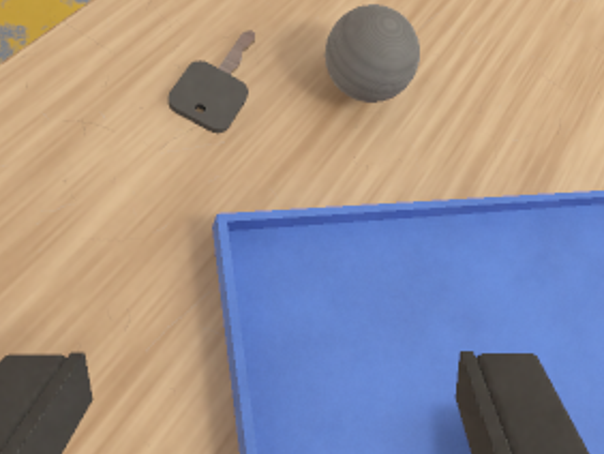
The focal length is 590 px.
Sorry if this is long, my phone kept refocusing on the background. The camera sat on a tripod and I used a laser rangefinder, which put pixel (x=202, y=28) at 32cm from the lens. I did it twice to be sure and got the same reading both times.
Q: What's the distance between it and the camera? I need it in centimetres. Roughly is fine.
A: 32cm
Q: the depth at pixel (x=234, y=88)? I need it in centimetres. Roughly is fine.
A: 31cm
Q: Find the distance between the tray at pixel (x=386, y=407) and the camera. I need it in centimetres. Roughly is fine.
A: 27cm
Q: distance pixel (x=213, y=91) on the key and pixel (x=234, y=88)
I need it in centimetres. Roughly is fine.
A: 1cm
